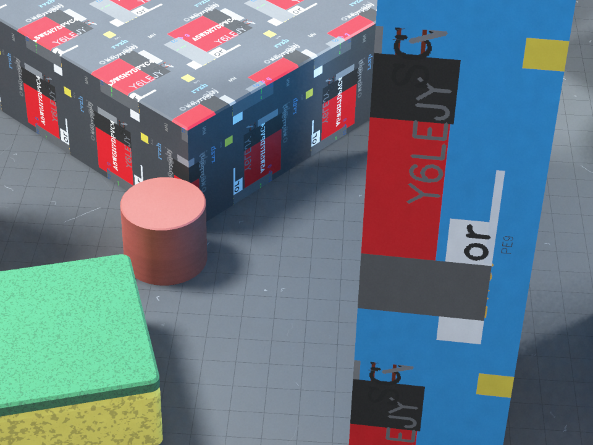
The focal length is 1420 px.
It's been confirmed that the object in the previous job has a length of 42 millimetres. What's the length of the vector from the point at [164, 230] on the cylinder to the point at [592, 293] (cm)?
17.8
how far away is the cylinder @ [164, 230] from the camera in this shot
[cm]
57
